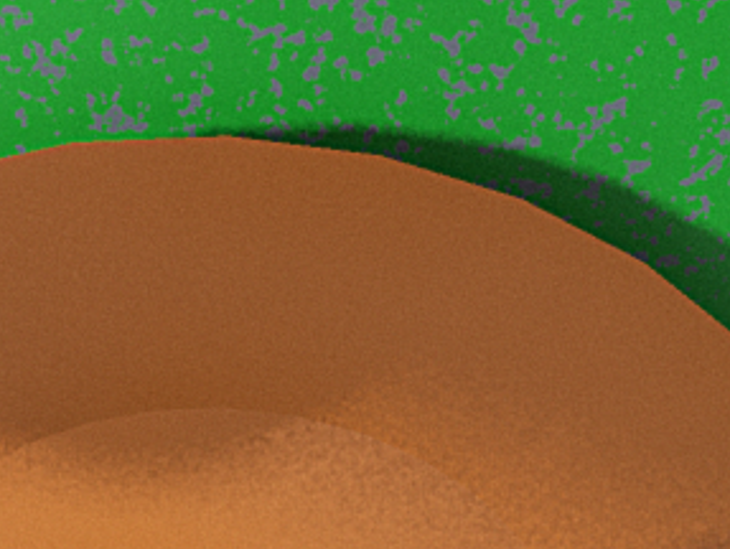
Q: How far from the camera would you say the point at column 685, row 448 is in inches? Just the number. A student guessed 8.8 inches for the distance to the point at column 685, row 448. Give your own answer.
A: 6.5
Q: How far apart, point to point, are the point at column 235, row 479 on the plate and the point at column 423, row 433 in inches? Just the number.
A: 1.3
